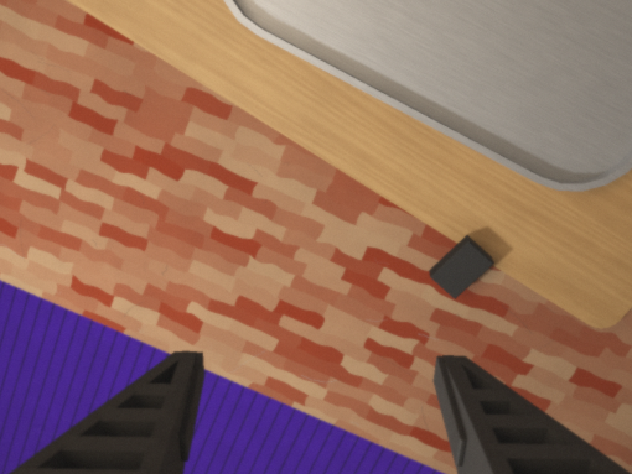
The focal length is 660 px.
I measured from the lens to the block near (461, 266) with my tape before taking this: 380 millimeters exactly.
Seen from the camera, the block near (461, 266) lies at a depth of 380 millimeters.
